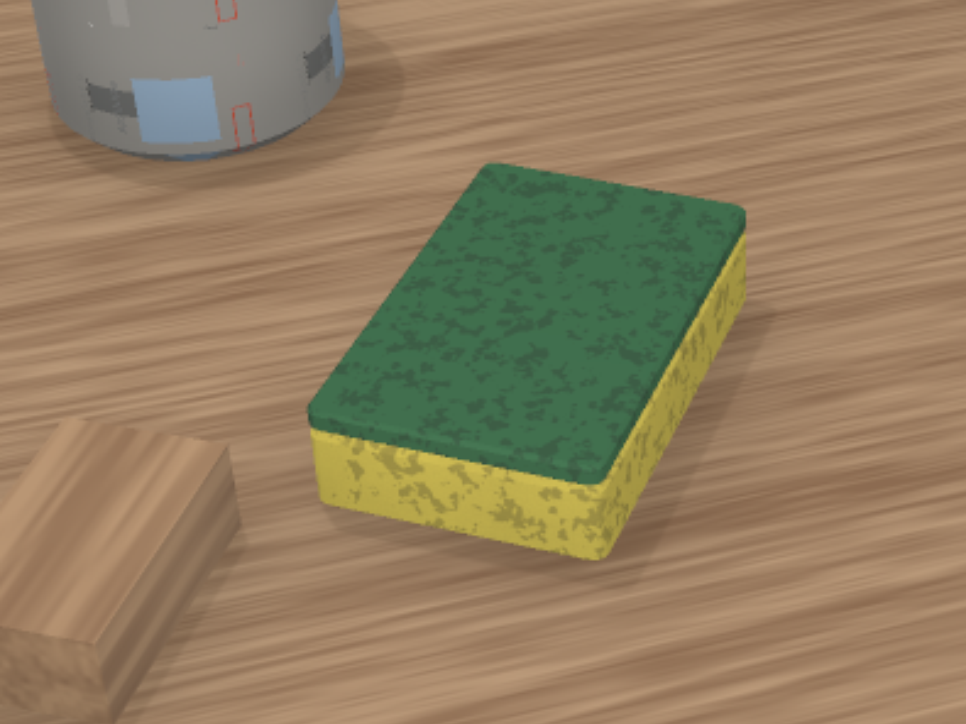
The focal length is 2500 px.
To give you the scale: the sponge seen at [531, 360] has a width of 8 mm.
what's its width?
It looks closer to 8 centimetres, so I'd double-check that 8 mm.
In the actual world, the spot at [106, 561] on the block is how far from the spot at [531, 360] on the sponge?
11 centimetres.
